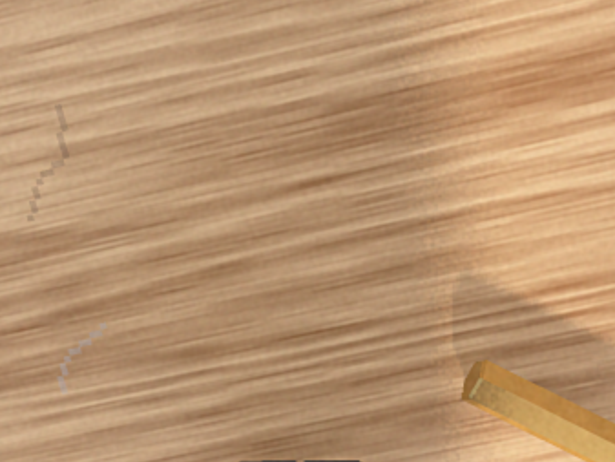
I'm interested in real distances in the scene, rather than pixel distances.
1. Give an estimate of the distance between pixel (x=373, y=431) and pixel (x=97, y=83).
4.7 cm
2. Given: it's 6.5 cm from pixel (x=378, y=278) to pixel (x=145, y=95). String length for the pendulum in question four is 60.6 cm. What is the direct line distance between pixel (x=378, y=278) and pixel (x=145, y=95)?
6.5 cm
